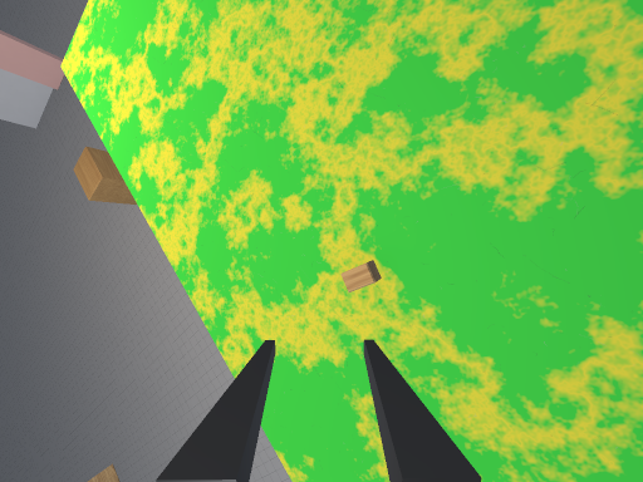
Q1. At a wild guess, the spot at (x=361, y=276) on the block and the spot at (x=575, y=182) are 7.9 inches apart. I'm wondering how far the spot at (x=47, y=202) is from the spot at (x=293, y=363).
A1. 103.2 inches

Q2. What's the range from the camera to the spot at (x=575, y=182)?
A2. 7.7 inches

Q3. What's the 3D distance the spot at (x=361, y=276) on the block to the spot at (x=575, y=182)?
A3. 7 inches

